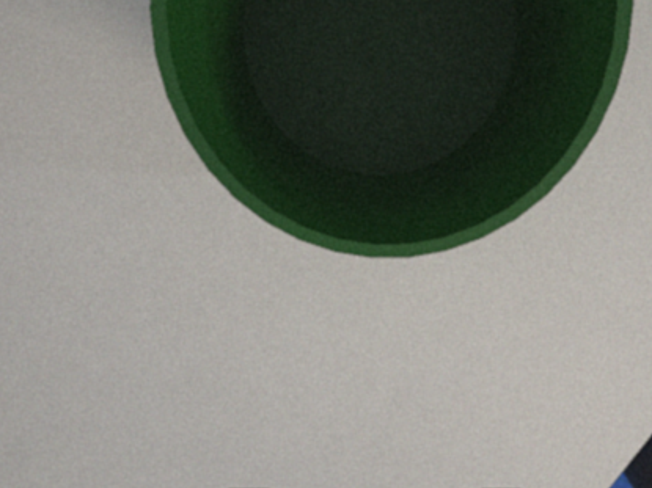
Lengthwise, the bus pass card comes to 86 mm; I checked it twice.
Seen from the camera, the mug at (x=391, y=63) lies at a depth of 208 mm.
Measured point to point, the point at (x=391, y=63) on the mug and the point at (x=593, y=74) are 86 mm apart.
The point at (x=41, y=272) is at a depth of 238 mm.
